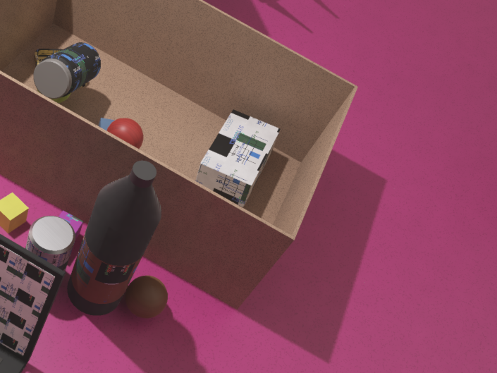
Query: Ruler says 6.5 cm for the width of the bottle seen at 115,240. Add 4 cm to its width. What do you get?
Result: 10.5 cm
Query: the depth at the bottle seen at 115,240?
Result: 65.2 cm
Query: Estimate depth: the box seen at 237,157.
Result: 92.3 cm
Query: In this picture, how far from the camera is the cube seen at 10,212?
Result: 79.4 cm
